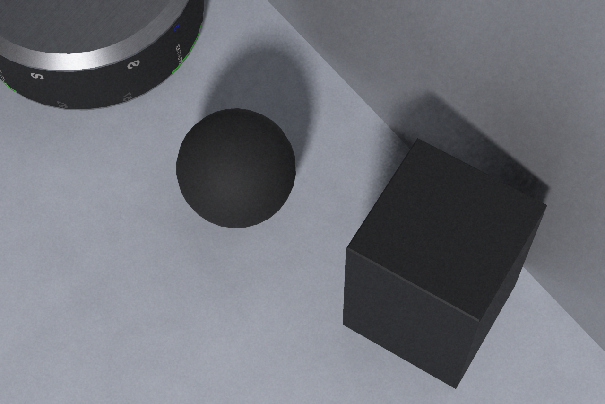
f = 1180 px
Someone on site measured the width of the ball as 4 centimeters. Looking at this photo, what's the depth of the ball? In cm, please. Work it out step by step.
True size ≈ 4.0 cm (your figure)
Opposite edges: (176, 168), (295, 168)
Size in pixels = 295 - 176 = 119 px
Depth = focal length × true size / size in pixels = 1180 × 4.0 / 119 = 39.7 cm
